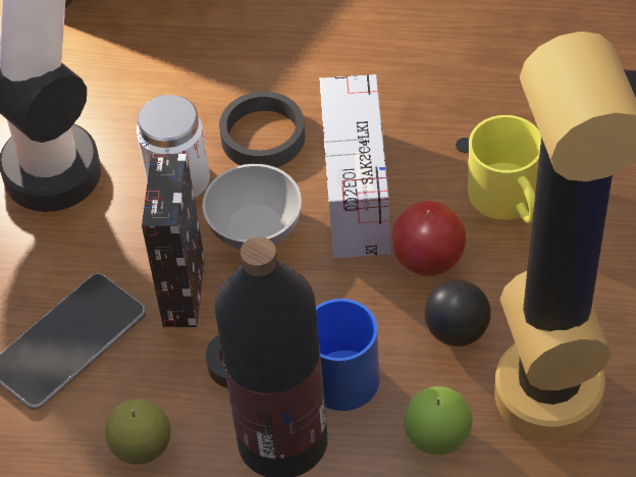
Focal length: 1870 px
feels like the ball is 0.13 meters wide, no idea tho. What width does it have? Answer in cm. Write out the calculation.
Depth ~ 184.9 cm
Endpoints: (434, 336), (481, 289)
Apparent size = sqrt((481 - 434)**2 + (336 - 289)**2) = 66 px
Physical size = depth * apparent size / focal length = 184.9 * 66 / 1870 = 6.5 cm
